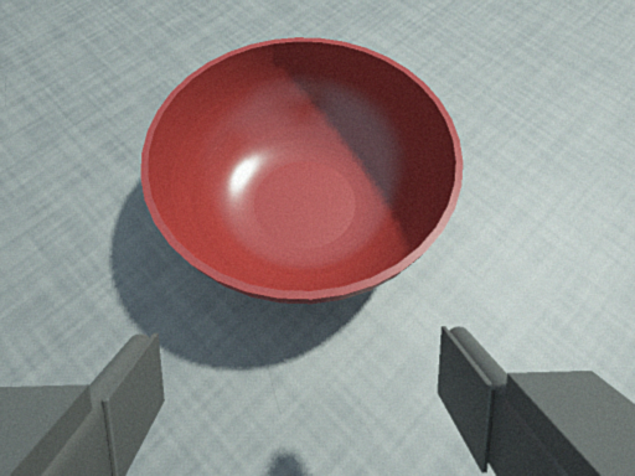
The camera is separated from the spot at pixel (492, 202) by 23 cm.
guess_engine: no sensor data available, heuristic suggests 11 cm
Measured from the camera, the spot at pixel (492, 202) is 23 cm away.
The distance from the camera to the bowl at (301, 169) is 23.4 cm.
